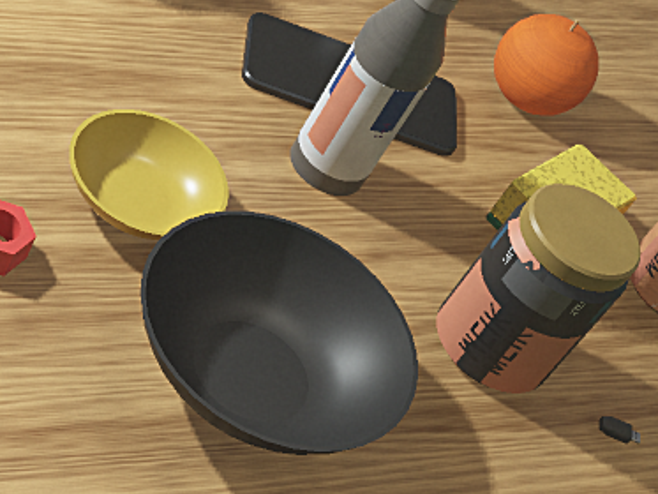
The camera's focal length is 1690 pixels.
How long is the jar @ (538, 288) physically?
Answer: Approximately 132 millimetres
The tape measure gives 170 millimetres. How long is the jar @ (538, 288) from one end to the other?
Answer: 170 millimetres
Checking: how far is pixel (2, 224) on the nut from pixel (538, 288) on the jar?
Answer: Approximately 405 millimetres
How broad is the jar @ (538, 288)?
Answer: Approximately 100 millimetres
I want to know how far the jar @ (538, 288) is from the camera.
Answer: Approximately 1264 millimetres
